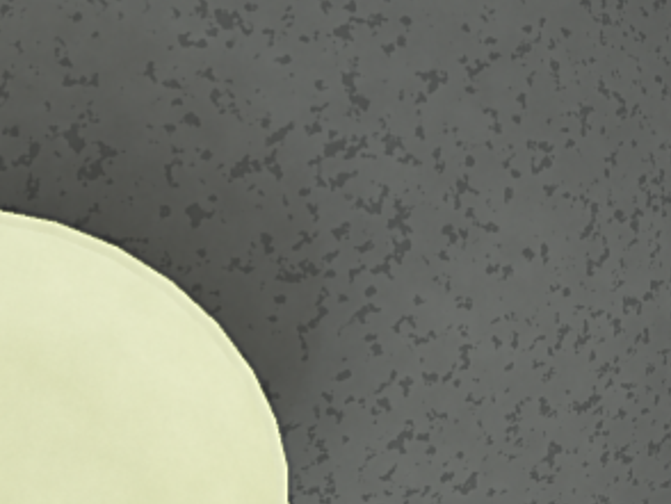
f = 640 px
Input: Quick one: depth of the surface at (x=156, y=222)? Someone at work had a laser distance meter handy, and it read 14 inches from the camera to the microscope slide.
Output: Approximately 7 inches
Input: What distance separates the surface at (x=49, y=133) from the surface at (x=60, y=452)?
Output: Approximately 3.9 inches
